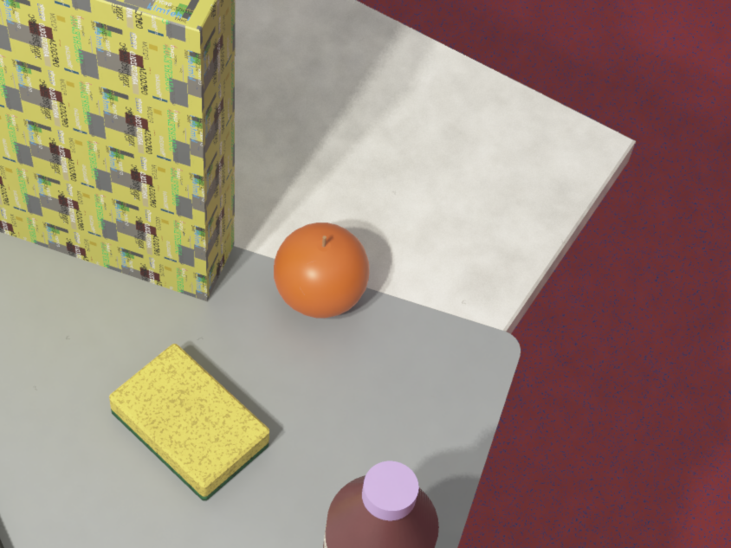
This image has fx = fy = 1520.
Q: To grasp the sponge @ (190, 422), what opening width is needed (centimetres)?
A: 6.5 cm
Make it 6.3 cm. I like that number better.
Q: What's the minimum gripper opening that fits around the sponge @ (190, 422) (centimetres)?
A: 6.5 cm
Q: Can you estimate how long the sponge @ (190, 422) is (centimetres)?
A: 9.8 cm
